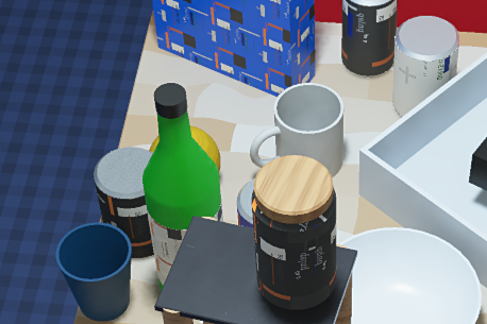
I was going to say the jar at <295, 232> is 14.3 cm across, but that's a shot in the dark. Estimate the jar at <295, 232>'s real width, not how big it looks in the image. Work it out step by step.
Distance ≈ 119.5 cm
Edges: (254, 232), (335, 232)
Apparent size = 335 - 254 = 81 px
Focal length ≈ 1440 px
Actual size = distance * apparent size / focal length = 119.5 * 81 / 1440 = 6.7 cm
